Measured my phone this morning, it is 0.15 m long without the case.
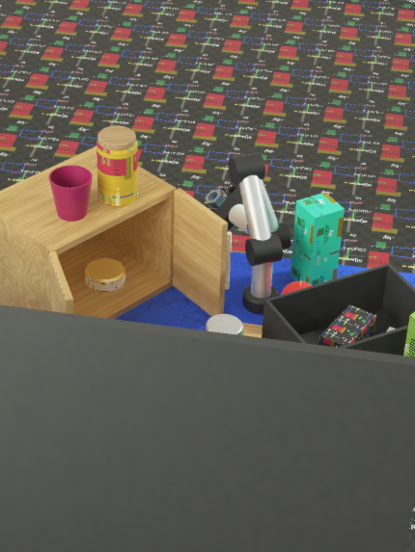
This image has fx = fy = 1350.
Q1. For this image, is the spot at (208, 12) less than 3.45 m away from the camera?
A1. No.

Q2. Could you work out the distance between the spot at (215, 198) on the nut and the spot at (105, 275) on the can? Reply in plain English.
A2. They're about 0.33 m apart.

